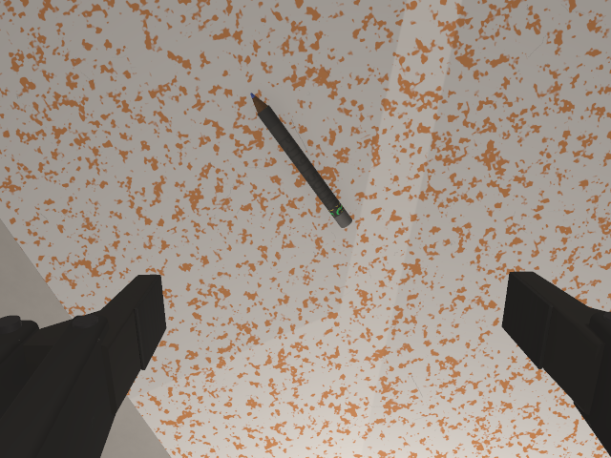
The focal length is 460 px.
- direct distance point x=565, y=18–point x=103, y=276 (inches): 18
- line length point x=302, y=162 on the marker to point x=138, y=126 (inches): 6
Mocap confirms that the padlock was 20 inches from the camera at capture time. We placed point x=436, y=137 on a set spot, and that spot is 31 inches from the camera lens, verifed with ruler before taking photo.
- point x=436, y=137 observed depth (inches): 31
